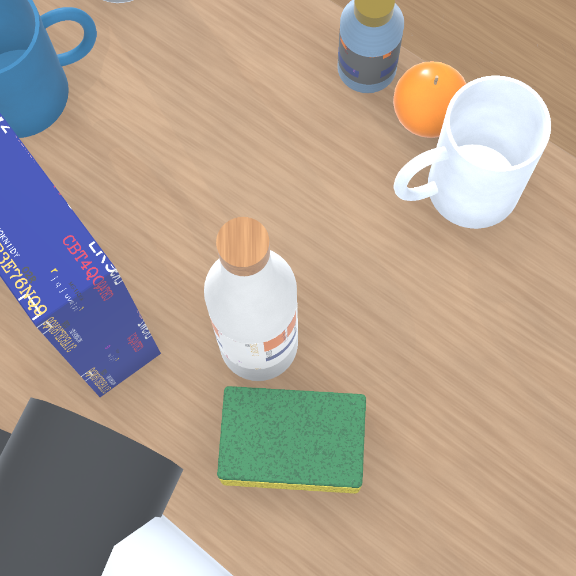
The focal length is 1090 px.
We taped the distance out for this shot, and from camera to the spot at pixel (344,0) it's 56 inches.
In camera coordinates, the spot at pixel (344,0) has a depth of 56 inches.
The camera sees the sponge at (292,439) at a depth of 27 inches.
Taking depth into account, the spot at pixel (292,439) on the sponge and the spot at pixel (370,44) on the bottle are 10.6 inches apart.
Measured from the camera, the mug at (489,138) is 30.1 inches away.
